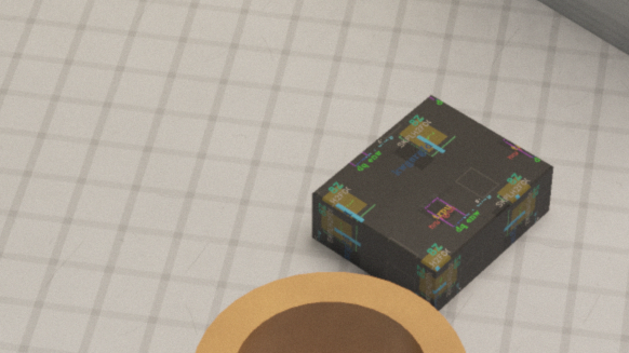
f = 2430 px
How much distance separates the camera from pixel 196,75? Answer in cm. I'd estimate 112.1 centimeters.
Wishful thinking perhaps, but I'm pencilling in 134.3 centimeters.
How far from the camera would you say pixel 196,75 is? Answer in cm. I'd estimate 112.1 centimeters.
